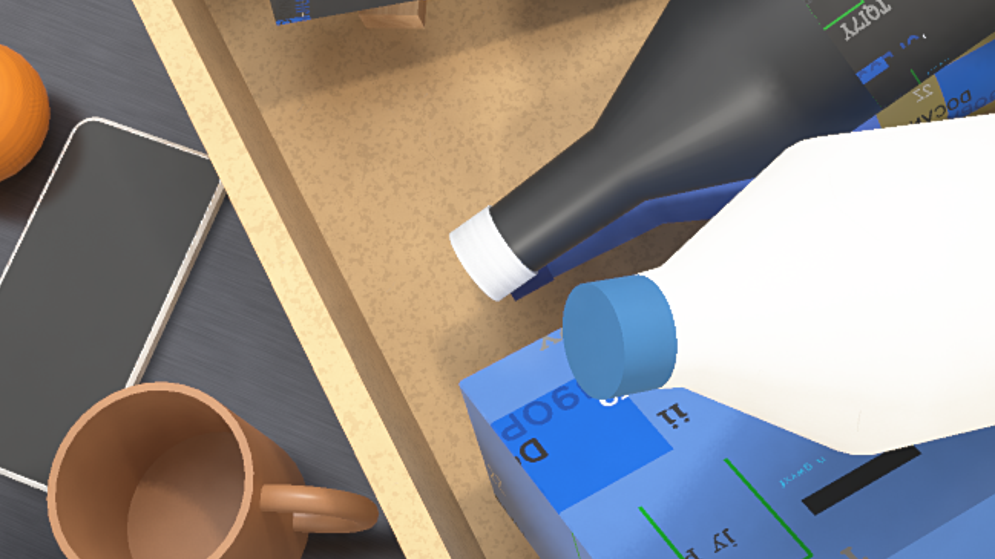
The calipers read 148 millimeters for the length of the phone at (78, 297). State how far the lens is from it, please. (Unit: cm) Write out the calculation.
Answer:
True size = 14.8 cm (your figure)
Endpoints: (0, 473), (162, 139)
Size in pixels = √((162 − 0)² + (473 − 139)²) = 371 px
Focal length ≈ 2090 px
Distance from the camera = focal length × true size ÷ size in pixels = 2090 × 14.8 ÷ 371 = 83.4 cm
